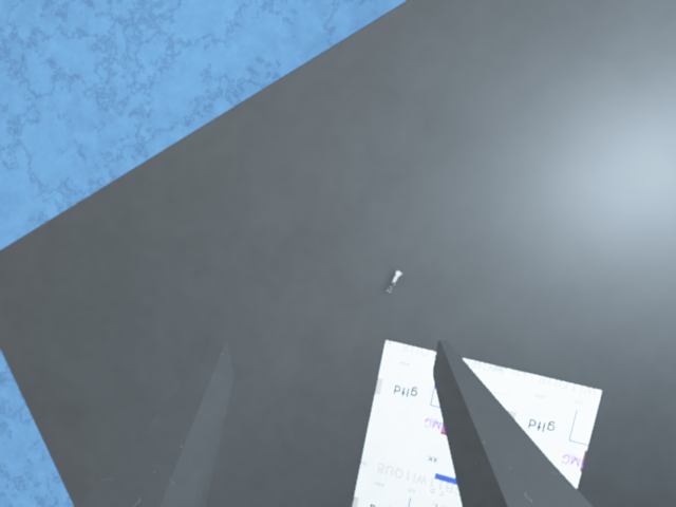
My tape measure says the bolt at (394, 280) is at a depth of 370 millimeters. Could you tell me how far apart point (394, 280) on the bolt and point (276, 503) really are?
As the crow flies, point (394, 280) on the bolt to point (276, 503) is 271 millimeters.
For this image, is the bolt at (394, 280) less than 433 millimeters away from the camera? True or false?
True.
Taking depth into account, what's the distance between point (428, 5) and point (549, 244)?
Straight-line distance, point (428, 5) to point (549, 244): 246 millimeters.
